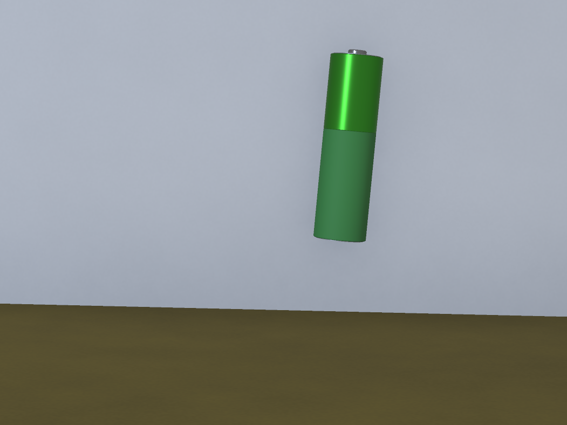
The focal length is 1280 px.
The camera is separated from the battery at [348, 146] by 34.1cm.
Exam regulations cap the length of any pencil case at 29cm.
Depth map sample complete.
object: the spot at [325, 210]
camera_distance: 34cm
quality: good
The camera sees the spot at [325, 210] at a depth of 34cm.
